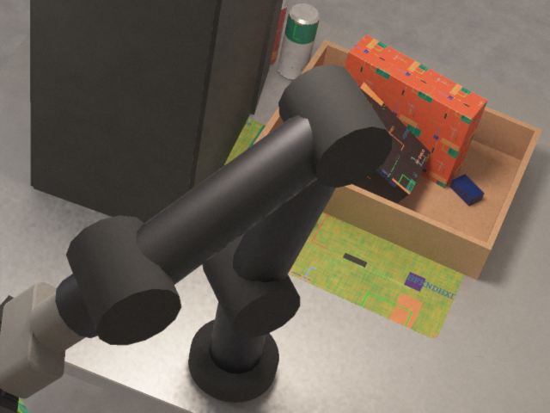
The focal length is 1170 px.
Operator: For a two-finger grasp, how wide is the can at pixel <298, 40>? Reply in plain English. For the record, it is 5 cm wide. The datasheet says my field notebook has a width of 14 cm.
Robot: The width across the can at pixel <298, 40> works out to 5 cm.
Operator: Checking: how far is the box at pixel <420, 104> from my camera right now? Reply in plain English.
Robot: The depth of the box at pixel <420, 104> is 181 cm.
